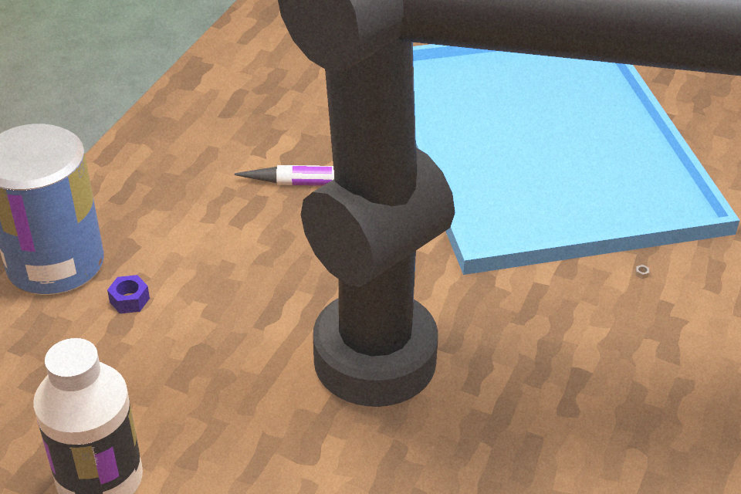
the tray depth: 1005mm
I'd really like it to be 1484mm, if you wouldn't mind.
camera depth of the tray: 1005mm
